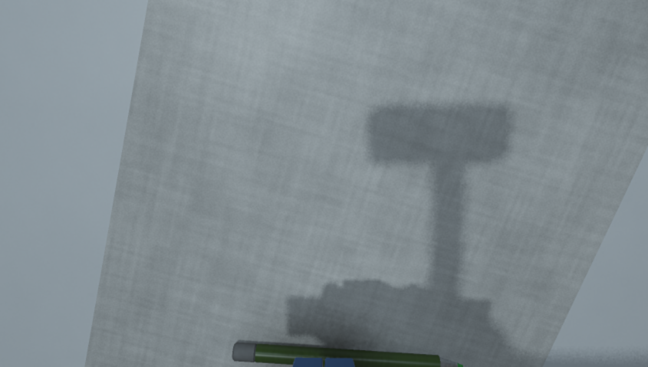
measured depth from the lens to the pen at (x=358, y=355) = 24cm.
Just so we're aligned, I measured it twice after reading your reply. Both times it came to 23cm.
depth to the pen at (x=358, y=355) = 23cm.
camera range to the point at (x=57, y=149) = 21cm.
